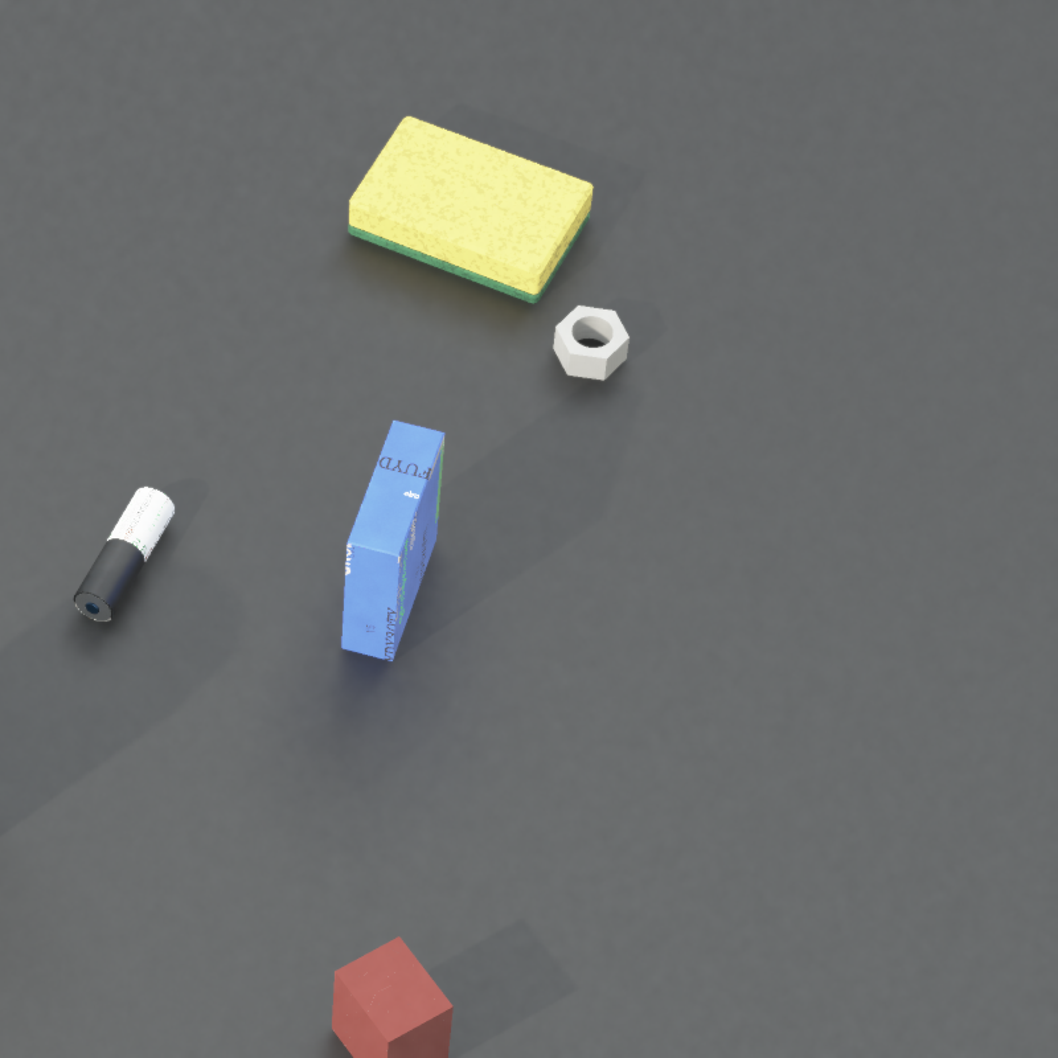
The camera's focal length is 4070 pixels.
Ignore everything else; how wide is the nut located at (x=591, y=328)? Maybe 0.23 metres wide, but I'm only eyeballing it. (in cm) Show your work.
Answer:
Distance from the camera ~ 202.6 cm
Edge pixels: (554, 337), (627, 348)
Span in pixels = sqrt((627 - 554)**2 + (348 - 337)**2) = 74 px
Physical span = distance from the camera * span in pixels / focal length = 202.6 * 74 / 4070 = 3.7 cm
